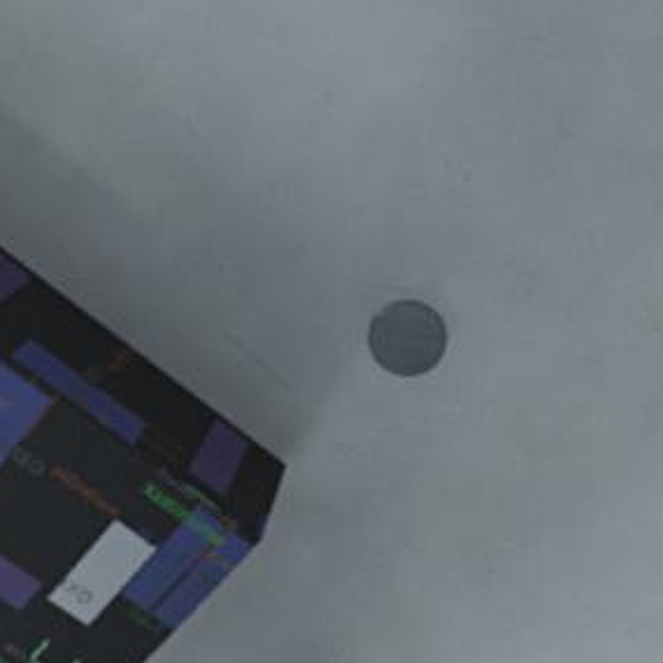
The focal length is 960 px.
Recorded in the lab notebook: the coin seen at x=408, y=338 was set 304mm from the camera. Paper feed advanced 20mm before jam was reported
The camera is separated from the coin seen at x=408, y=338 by 304mm.
